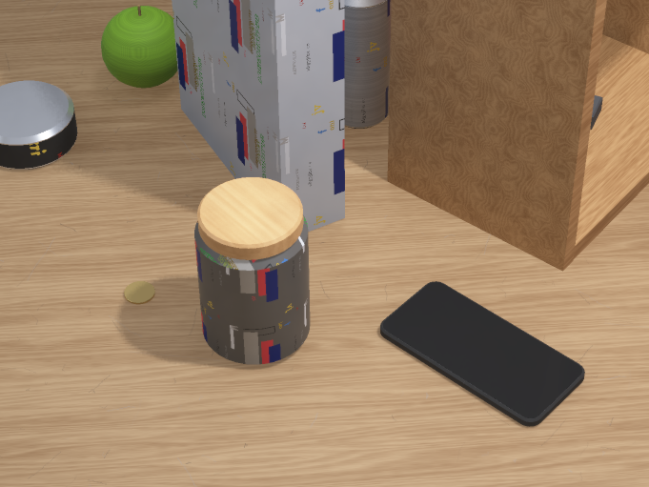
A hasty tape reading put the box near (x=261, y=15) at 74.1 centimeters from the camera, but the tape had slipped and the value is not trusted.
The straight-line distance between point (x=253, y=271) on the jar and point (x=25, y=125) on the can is 32.2 centimeters.
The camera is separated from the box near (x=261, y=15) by 118 centimeters.
